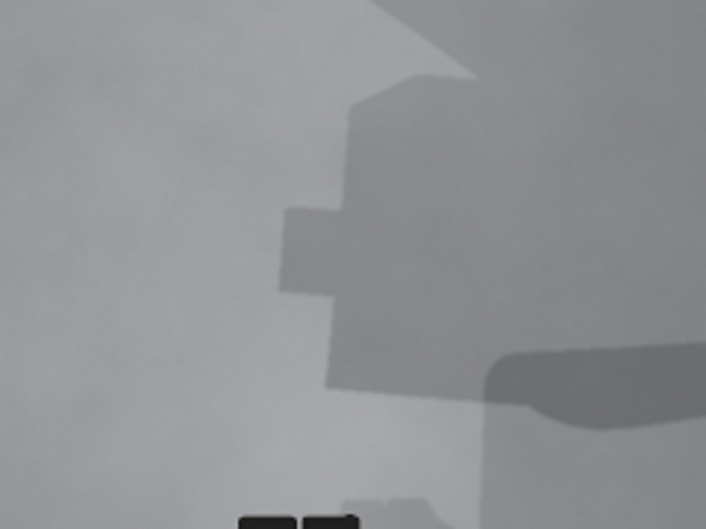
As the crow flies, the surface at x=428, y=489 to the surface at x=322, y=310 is 0.051m.
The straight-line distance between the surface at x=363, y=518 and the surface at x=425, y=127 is 0.096m.
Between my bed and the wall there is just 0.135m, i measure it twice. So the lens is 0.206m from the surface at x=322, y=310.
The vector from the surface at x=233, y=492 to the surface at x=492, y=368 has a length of 0.071m.
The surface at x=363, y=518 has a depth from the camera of 0.21m.
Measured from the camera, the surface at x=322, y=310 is 0.206m away.
